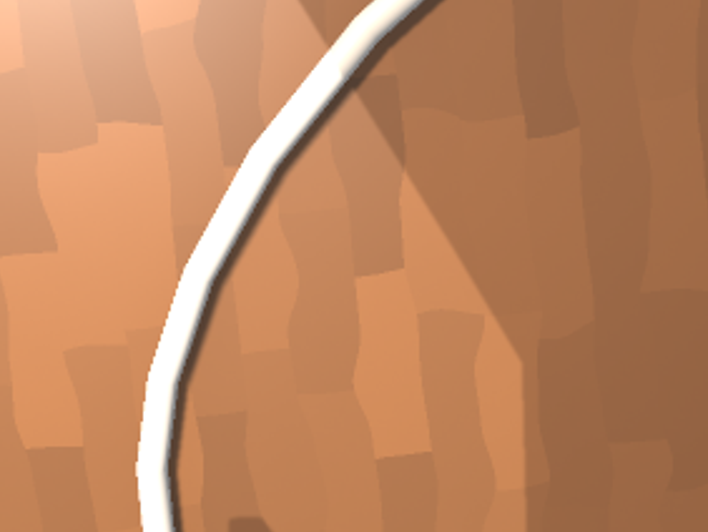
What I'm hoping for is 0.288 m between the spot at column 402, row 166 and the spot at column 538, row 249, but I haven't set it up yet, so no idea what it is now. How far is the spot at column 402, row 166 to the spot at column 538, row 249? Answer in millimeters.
30 millimeters
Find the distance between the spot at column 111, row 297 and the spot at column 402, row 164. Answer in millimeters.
61 millimeters
